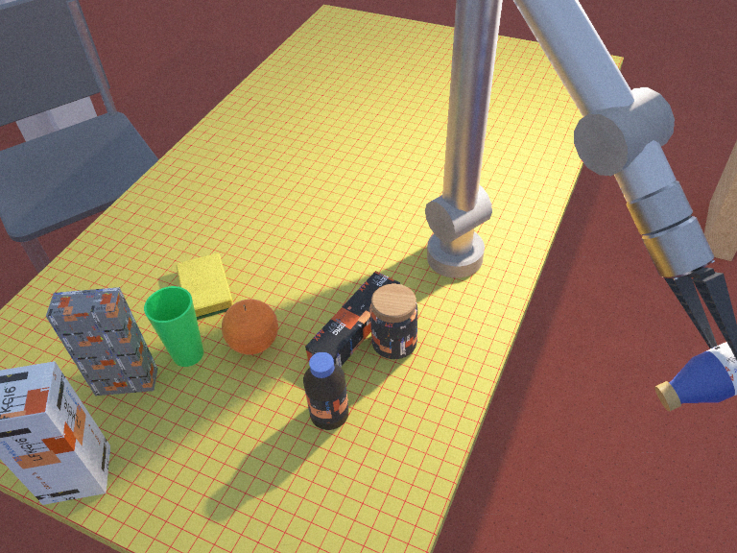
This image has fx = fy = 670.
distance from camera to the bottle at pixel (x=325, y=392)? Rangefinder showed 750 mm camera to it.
750 mm
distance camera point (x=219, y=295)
930 mm
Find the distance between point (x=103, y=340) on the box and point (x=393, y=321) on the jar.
339 mm
